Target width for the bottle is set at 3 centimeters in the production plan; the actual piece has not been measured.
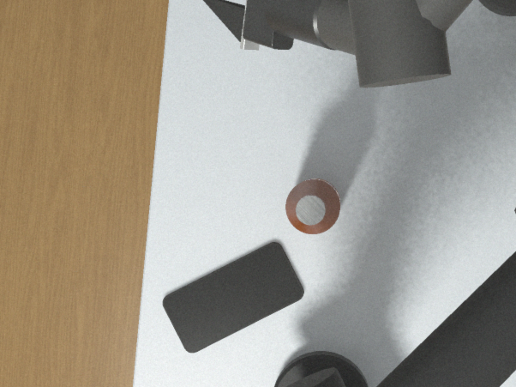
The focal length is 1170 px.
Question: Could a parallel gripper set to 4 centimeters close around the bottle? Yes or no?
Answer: no

